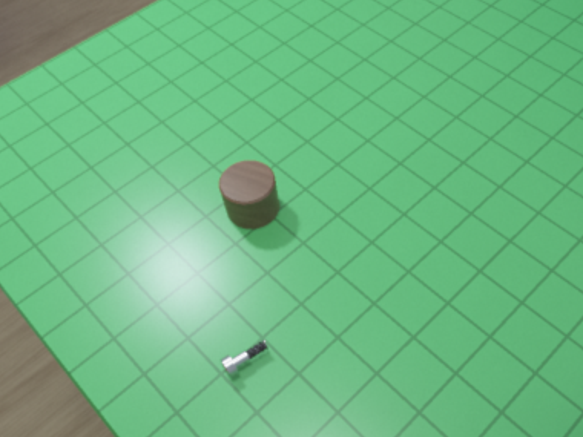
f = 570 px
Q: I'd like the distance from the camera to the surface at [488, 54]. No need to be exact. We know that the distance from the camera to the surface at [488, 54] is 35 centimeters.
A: You said it's 35 centimeters.
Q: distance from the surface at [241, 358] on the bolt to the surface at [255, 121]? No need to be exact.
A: 15 centimeters
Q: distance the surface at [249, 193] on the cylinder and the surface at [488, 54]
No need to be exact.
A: Straight line: 18 centimeters.
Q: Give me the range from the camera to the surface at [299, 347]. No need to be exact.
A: That's 25 centimeters.
